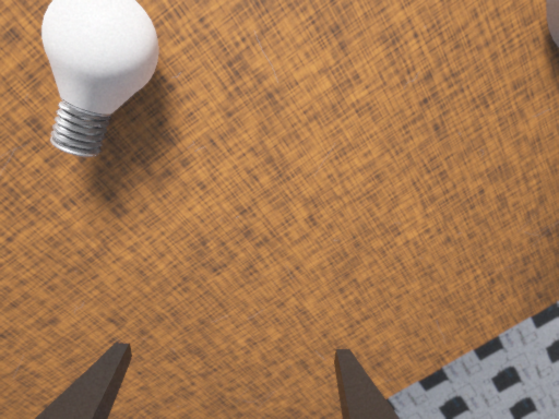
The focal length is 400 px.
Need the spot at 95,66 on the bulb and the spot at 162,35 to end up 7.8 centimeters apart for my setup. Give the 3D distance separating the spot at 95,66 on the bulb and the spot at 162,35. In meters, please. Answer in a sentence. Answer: They're about 0.059 m apart.
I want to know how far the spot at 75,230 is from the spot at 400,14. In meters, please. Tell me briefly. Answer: approx 0.25 m
